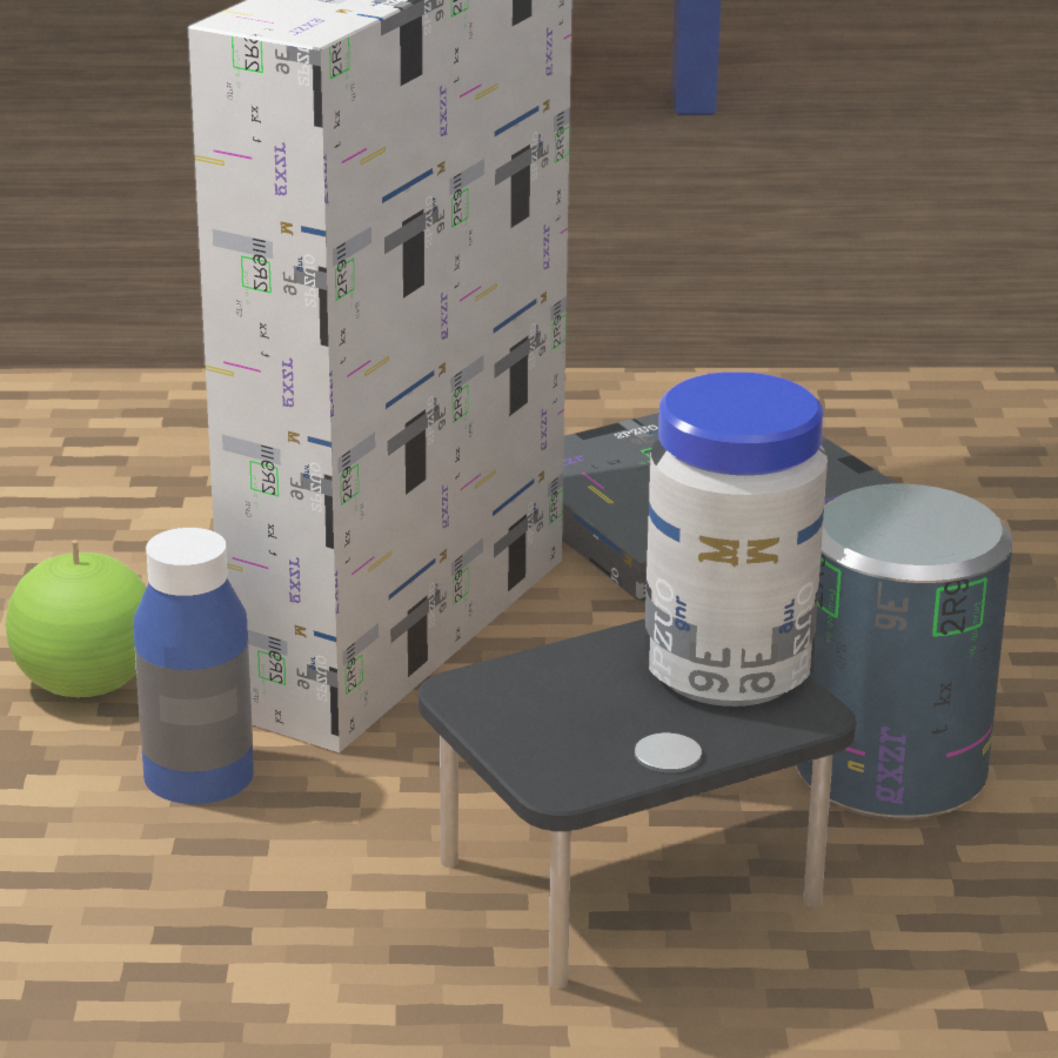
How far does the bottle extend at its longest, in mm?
about 108 mm
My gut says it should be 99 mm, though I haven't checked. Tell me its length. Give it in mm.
about 108 mm
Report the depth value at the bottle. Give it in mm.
about 1006 mm
